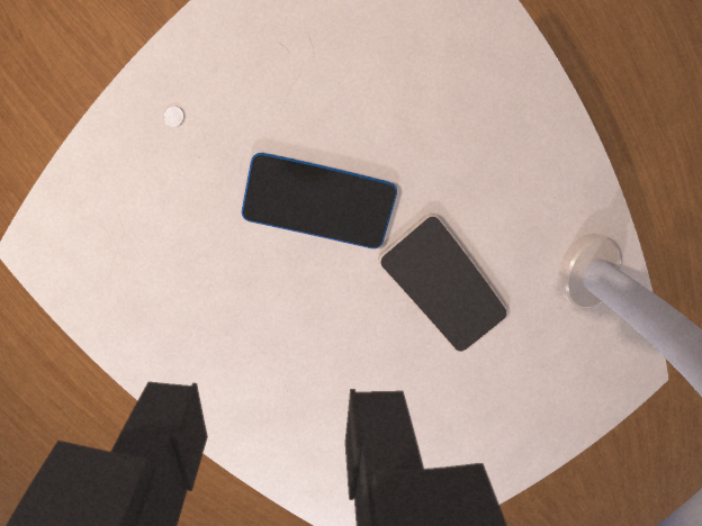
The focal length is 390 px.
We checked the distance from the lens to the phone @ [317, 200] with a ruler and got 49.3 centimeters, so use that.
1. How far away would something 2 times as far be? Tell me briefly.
That comes to 98.6 centimeters.
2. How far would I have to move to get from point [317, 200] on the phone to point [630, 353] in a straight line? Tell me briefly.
70.5 centimeters
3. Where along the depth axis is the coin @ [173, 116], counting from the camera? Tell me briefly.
44.3 centimeters from the camera.
